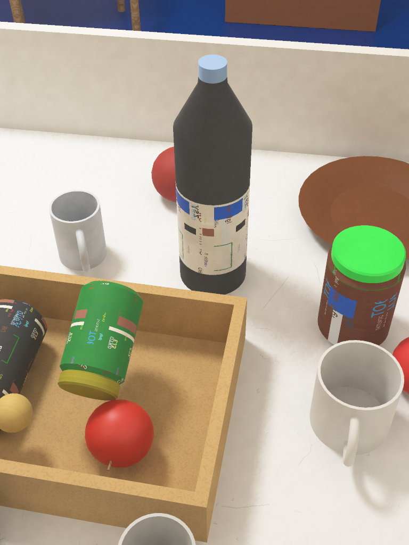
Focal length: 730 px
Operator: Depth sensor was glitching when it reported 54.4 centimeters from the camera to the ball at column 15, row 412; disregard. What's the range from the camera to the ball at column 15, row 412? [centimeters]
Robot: ~73.3 centimeters
